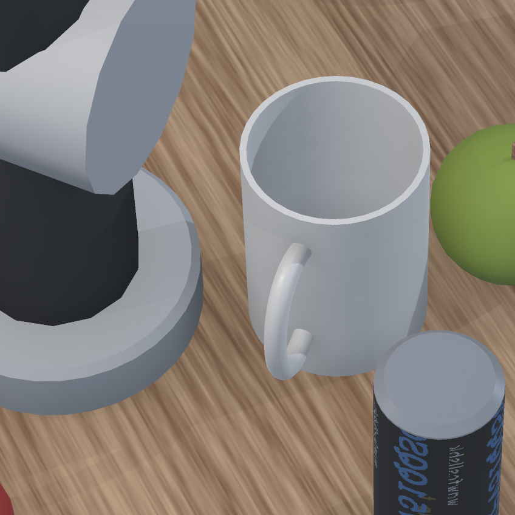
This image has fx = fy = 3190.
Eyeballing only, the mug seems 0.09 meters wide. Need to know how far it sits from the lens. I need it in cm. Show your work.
Physical span ~ 8.1 cm
Opposite edges: (244, 231), (428, 221)
Apparent span = sqrt((428 - 244)**2 + (231 - 221)**2) = 184 px
Depth = focal length * physical span / apparent span = 3190 * 8.1 / 184 = 140.4 cm
